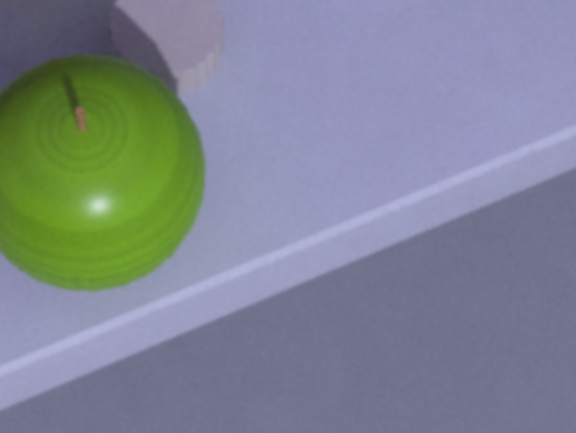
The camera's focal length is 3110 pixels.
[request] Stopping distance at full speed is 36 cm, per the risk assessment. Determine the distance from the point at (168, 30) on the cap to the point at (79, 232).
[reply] The segment joining the point at (168, 30) on the cap and the point at (79, 232) has a length of 8.6 cm.
